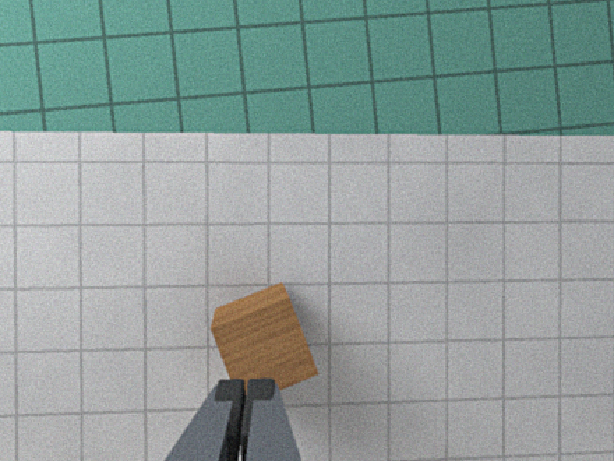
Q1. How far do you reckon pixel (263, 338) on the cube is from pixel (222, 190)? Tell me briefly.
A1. Taking depth into account, pixel (263, 338) on the cube and pixel (222, 190) are 66 millimeters apart.

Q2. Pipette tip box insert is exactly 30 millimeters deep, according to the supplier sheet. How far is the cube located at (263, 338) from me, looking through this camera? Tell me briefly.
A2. The depth of the cube located at (263, 338) is 176 millimeters.

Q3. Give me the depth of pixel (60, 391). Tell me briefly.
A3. The z-distance from the camera to pixel (60, 391) is 198 millimeters.

